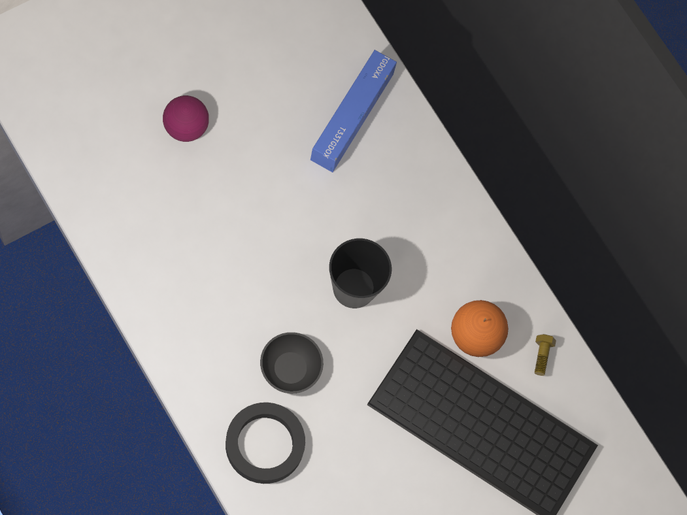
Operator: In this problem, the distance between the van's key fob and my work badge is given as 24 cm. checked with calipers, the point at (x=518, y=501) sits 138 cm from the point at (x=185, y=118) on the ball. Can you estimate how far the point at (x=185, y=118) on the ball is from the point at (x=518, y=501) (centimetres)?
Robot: 138
